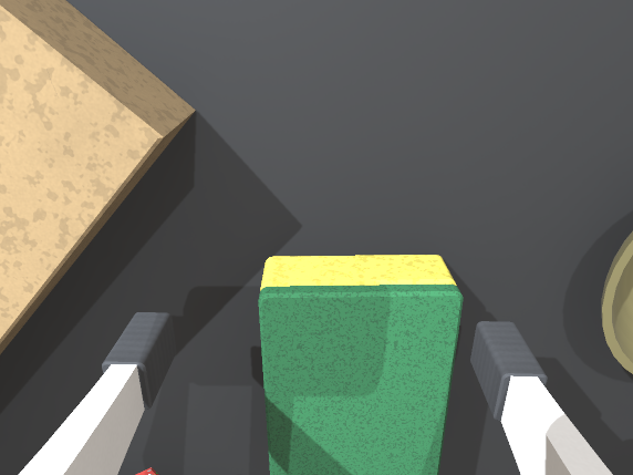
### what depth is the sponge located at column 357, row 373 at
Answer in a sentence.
Measured from the camera, the sponge located at column 357, row 373 is 152 mm away.

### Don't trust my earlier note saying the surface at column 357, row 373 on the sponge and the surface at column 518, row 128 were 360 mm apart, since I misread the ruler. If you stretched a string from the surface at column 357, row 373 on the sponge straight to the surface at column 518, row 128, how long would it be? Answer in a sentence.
The segment joining the surface at column 357, row 373 on the sponge and the surface at column 518, row 128 has a length of 90 mm.

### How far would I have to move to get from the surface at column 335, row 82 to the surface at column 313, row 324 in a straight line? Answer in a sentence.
The surface at column 335, row 82 and the surface at column 313, row 324 are 71 mm apart.

